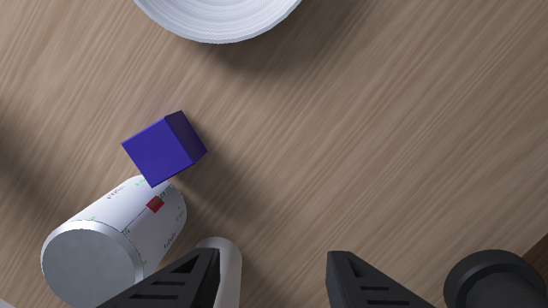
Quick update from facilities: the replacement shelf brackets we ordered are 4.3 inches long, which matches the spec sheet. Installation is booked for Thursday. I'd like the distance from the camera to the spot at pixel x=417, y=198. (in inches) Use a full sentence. The z-distance from the camera to the spot at pixel x=417, y=198 is 13 inches.
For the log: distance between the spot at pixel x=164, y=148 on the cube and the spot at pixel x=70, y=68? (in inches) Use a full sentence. Going straight from the spot at pixel x=164, y=148 on the cube to the spot at pixel x=70, y=68 covers 5 inches.
